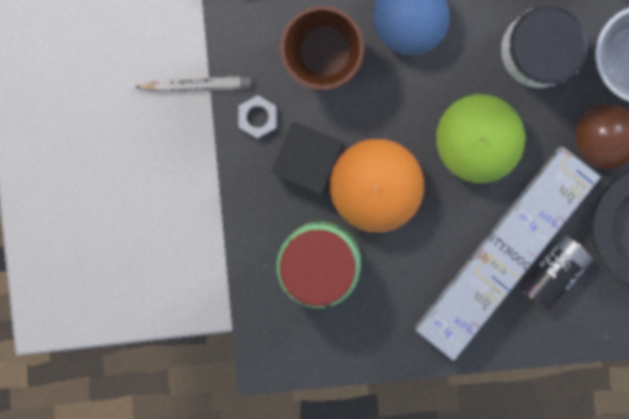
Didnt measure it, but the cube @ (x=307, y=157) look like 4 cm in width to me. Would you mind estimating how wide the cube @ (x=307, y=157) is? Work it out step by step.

Depth: about 186.4 cm
Edges: (281, 146), (331, 167)
Span in the image = sqrt((331 - 281)^2 + (167 - 146)^2) = 54 px
Focal length: about 2160 px
True span = depth * span in the image / focal length = 186.4 * 54 / 2160 = 4.7 cm
